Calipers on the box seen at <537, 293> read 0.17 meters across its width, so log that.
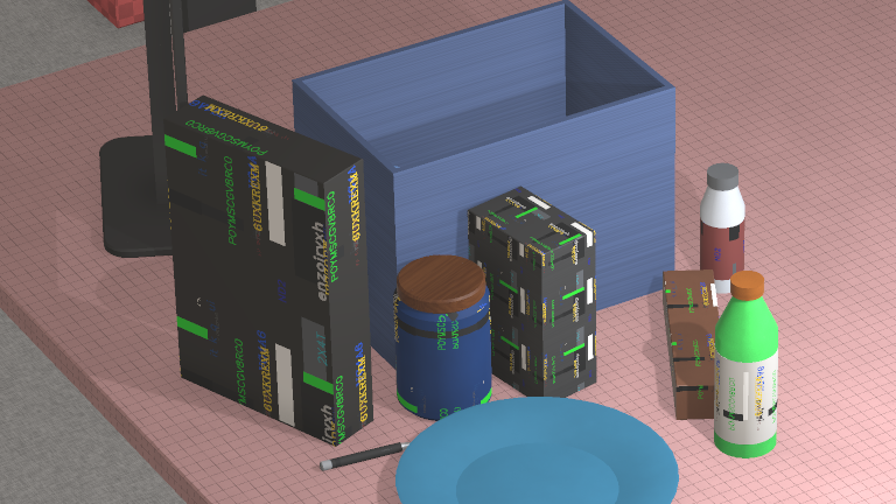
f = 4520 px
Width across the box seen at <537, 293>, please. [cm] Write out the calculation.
Real size ~ 17.0 cm, as given
There's nothing to calculate: the width is 17.0 cm.
